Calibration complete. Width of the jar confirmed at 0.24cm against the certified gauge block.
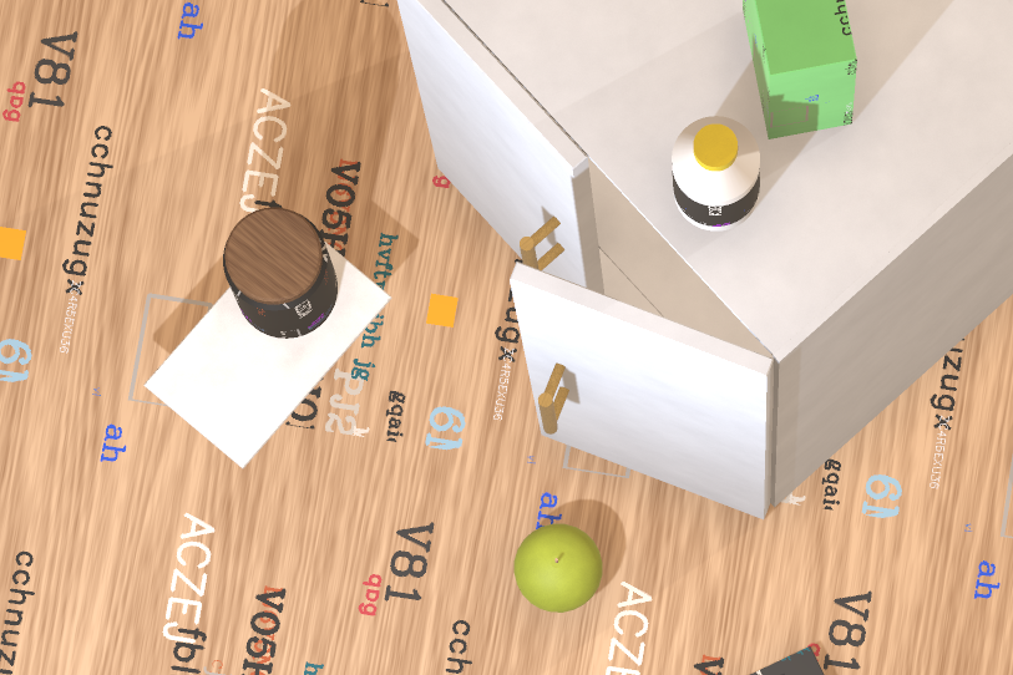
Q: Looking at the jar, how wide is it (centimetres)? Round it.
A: 0.24cm can't be right. It looks like about 8cm.
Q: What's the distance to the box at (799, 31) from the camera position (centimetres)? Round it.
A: About 359cm
